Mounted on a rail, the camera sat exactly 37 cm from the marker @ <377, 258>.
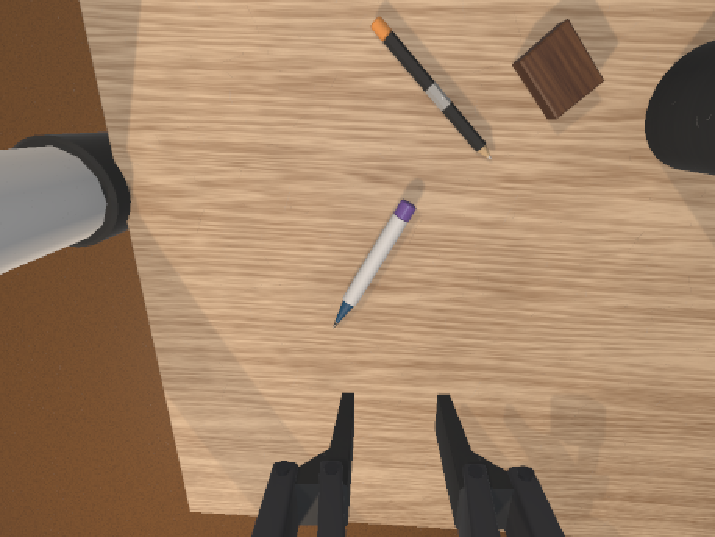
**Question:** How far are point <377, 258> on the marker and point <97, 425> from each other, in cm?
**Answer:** 193 cm

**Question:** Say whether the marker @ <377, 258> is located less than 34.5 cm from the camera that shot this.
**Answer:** nope

